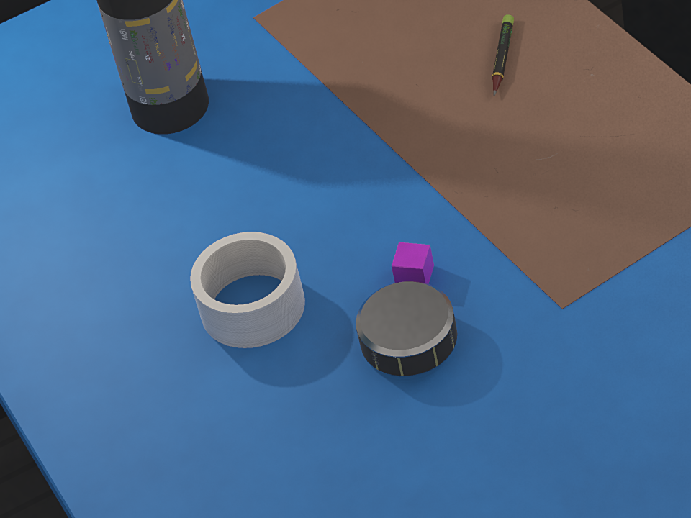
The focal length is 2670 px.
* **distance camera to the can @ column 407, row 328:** 229 centimeters
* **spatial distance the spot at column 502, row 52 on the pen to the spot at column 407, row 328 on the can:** 36 centimeters
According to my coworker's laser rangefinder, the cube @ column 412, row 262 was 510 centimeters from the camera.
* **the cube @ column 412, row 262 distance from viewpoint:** 510 centimeters
